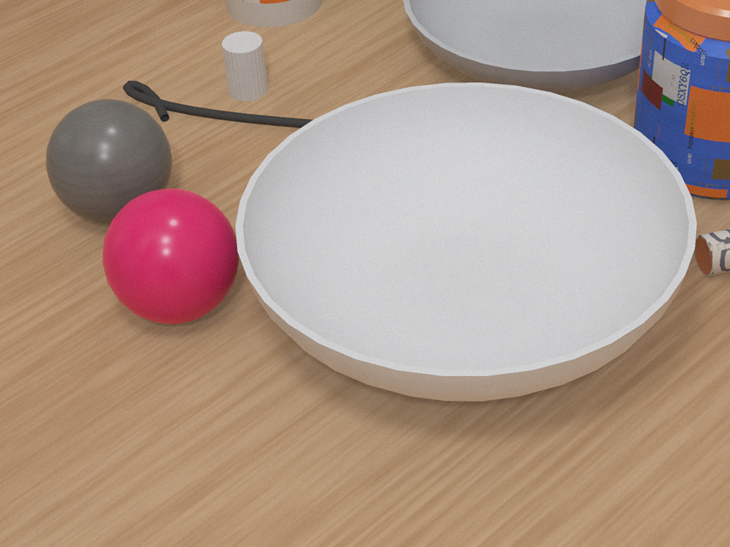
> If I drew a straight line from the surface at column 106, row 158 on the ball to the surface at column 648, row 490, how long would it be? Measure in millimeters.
Approximately 270 mm
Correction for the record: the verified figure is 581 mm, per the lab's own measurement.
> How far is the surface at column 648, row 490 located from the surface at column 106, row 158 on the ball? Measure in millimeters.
581 mm
